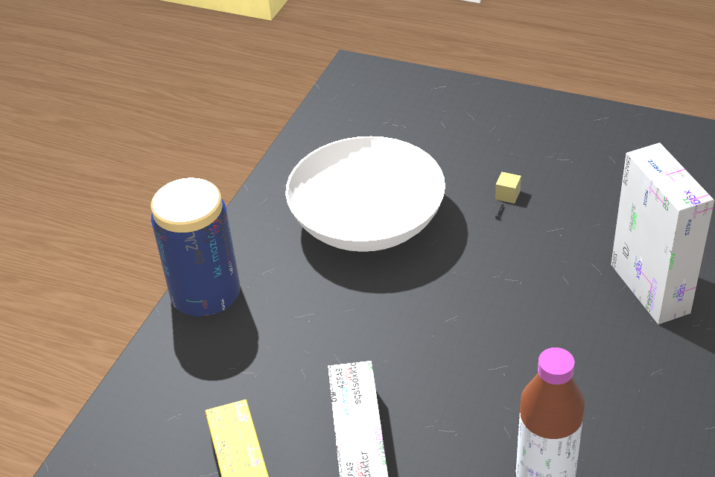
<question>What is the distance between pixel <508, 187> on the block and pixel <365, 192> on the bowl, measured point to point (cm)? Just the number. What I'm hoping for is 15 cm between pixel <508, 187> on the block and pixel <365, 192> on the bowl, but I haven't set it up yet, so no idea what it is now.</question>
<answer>17</answer>
